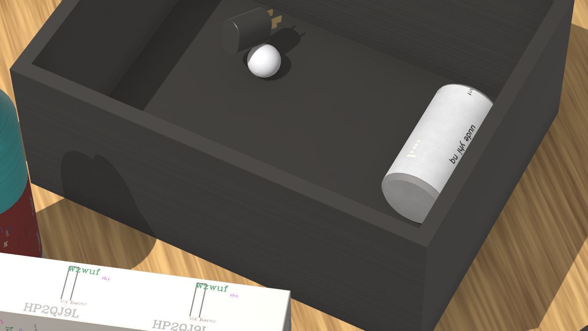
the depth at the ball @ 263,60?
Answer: It's about 2.05 m away.
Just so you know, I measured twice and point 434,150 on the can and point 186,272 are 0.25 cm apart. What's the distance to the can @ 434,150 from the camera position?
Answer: Close to 1.94 m.
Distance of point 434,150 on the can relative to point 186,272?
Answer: It looks closer to 0.25 m, so I'd double-check that 0.25 cm.
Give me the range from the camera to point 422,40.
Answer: The depth is 2.05 m.
